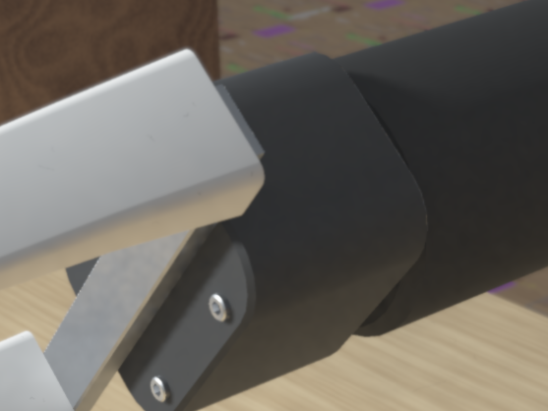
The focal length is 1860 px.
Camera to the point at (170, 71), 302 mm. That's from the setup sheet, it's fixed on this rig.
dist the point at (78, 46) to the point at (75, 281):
671 mm
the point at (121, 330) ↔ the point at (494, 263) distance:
76 mm
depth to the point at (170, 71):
302 mm
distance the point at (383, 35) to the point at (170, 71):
3743 mm
